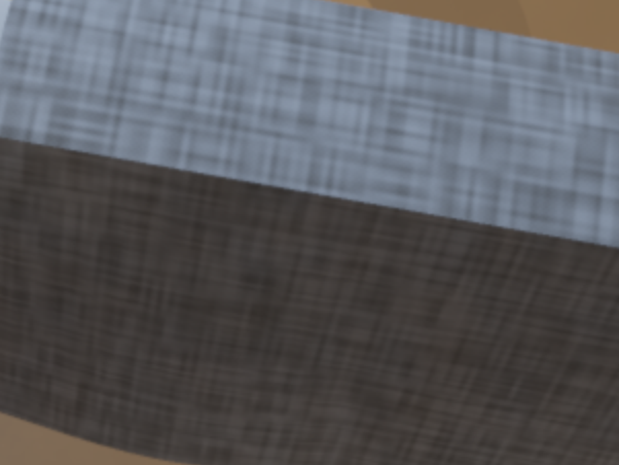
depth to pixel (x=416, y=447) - 10 inches.
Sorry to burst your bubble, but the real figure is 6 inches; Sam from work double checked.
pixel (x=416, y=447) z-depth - 6 inches.
